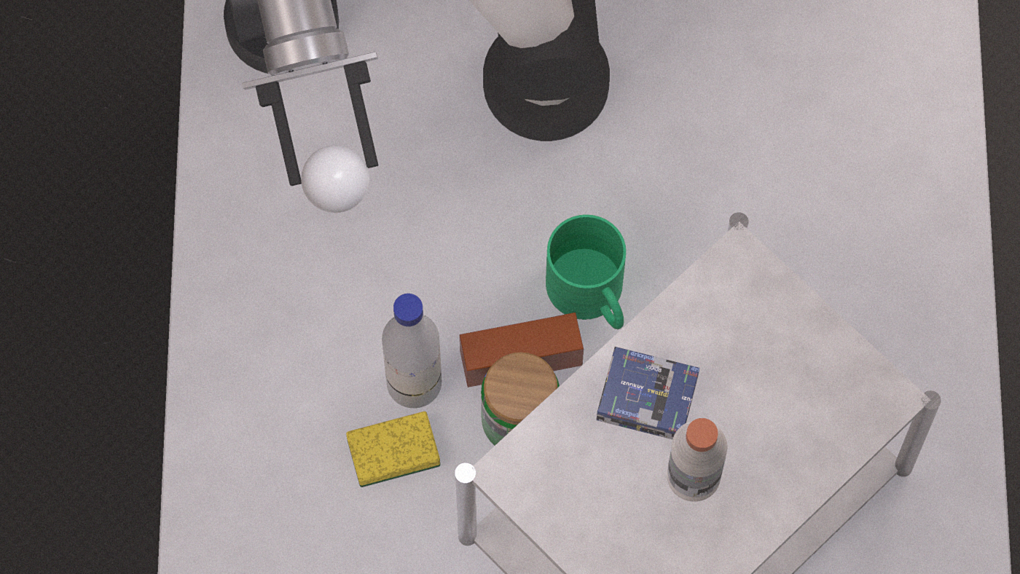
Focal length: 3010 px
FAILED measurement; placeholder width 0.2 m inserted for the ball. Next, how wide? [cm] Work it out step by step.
Depth ≈ 293.4 cm
Opposite edges: (311, 155), (359, 203)
Size in pixels = √((359 - 311)² + (203 - 155)²) = 68 px
Real size = depth × size in pixels / focal length = 293.4 × 68 / 3010 = 6.6 cm
